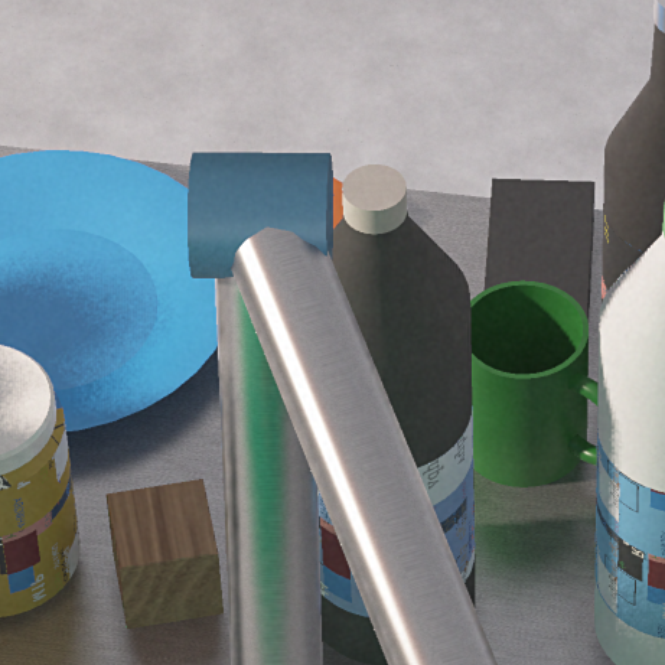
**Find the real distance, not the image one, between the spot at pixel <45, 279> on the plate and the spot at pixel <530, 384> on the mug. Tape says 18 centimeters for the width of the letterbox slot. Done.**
32 centimeters or so.

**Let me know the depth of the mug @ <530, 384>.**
Close to 223 centimeters.

